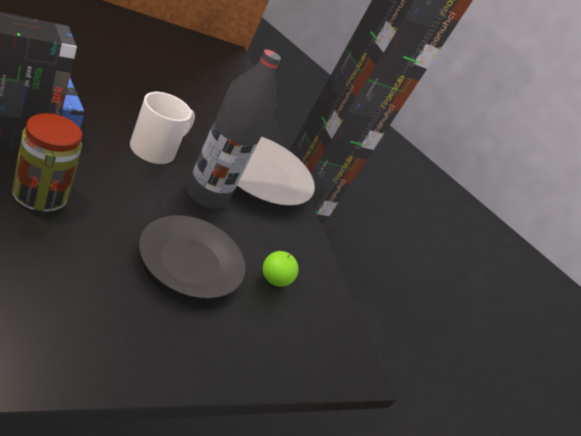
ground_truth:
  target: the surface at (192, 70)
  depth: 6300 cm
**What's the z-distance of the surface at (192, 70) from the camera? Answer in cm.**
About 140 cm, going by the photo. Is 6300 cm a typo?

